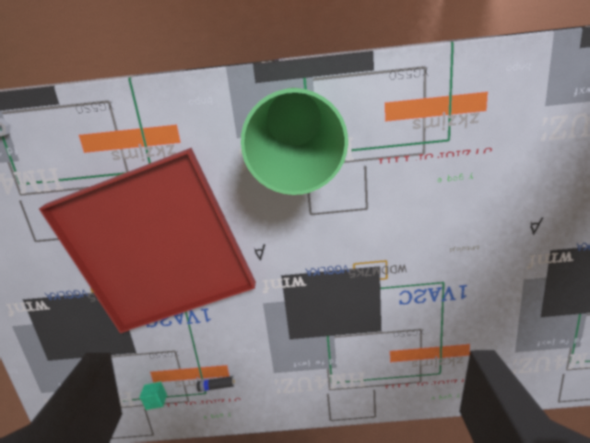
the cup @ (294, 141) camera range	474 millimeters
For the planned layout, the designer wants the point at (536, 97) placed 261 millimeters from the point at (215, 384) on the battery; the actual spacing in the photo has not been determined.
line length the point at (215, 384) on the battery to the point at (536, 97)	514 millimeters
